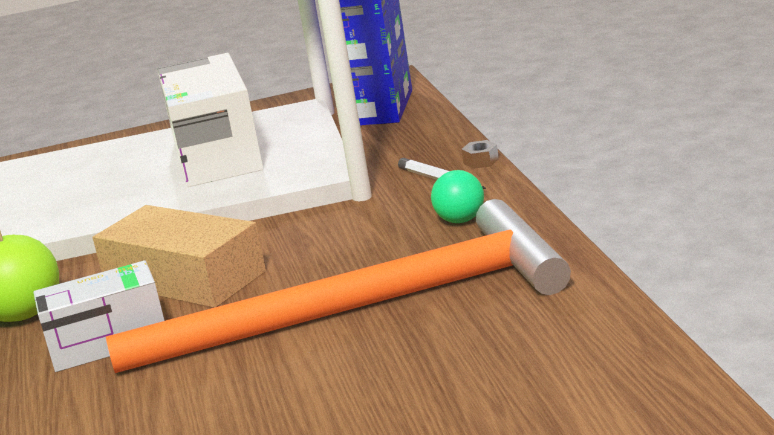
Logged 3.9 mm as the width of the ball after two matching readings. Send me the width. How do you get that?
3.9 mm can't be right, so I'll go by the picture.
Depth ≈ 95.8 cm
Edge pixels: (431, 196), (484, 196)
Span in pixels = 484 - 431 = 53 px
Focal length ≈ 1290 px
Actual span = depth × span in pixels / focal length = 95.8 × 53 / 1290 = 3.9 cm
